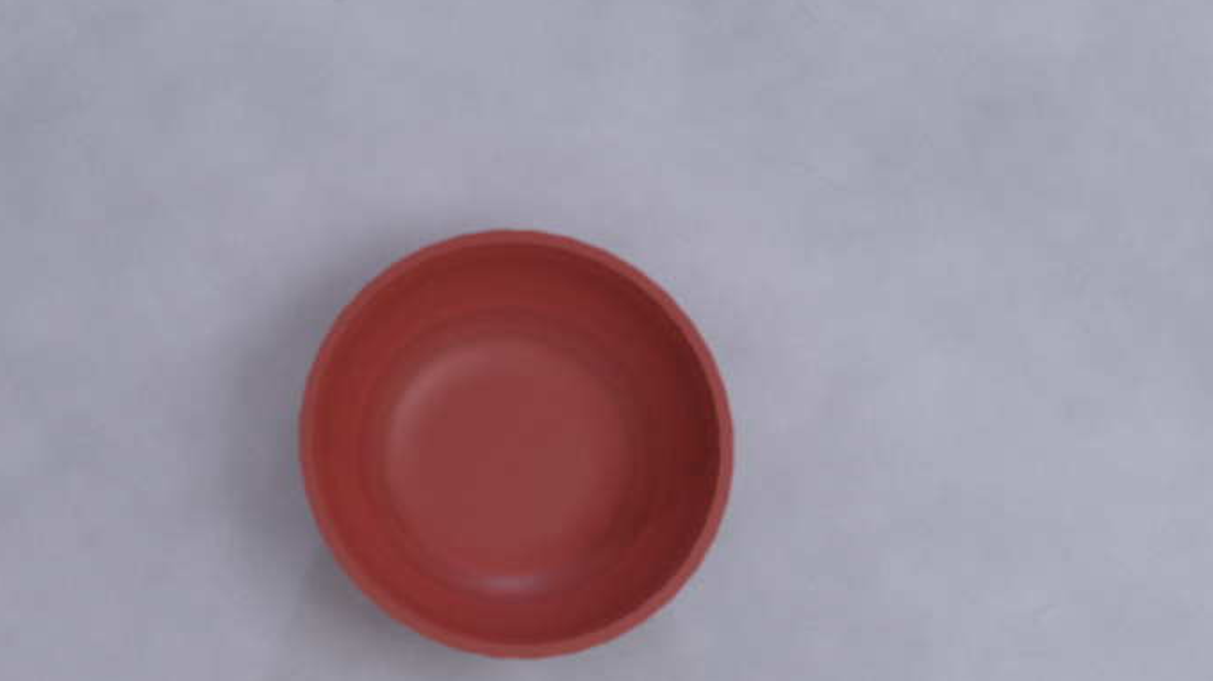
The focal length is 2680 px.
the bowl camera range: 60.4 centimeters
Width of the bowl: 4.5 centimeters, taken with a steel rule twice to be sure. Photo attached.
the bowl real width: 4.5 centimeters
